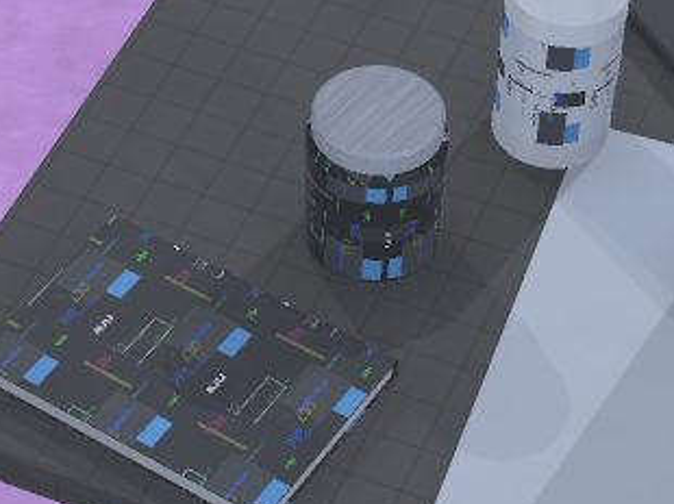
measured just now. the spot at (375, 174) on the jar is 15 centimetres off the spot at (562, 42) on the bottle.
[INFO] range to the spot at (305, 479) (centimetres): 140
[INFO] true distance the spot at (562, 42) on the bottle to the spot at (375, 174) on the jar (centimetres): 15
